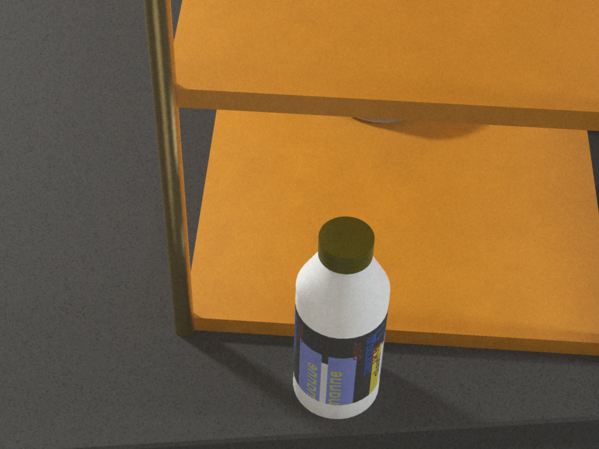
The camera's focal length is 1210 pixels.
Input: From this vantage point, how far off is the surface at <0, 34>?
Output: around 37.9 inches
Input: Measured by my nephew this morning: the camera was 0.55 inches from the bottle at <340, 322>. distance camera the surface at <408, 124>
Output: around 34.7 inches
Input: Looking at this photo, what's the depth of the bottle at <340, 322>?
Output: About 25.8 inches, going by the photo. Is 0.55 inches a typo?
